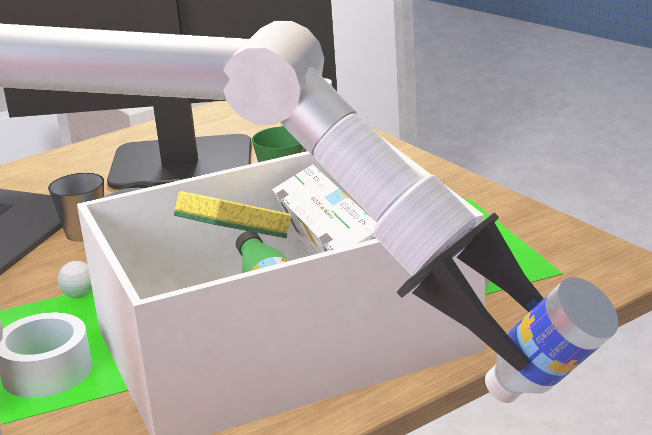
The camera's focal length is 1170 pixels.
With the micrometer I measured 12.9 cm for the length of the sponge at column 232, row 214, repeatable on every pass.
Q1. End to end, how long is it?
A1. 12.9 cm

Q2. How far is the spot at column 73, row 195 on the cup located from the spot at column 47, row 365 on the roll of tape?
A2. ~37 cm

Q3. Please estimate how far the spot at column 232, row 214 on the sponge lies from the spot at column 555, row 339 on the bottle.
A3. ~51.3 cm

